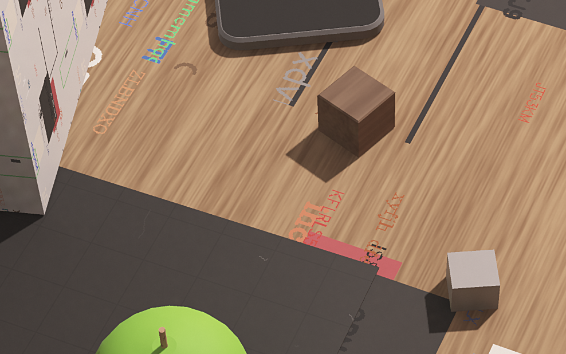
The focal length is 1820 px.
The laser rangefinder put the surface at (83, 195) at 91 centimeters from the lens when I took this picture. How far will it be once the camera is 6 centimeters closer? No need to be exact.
85 centimeters.

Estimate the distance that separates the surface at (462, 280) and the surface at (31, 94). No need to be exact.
~22 centimeters.

